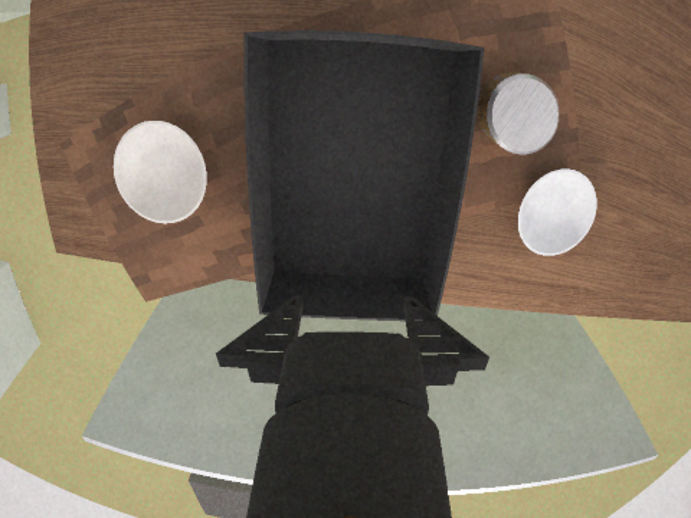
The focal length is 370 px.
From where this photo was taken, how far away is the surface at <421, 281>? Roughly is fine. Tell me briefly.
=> 45 cm, roughly.
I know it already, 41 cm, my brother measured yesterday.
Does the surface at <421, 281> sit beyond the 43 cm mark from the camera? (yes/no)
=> no
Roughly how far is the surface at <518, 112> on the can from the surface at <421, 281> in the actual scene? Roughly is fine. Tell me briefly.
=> 21 cm
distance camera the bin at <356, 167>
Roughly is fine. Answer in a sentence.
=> The camera is 35 cm from the bin at <356, 167>.
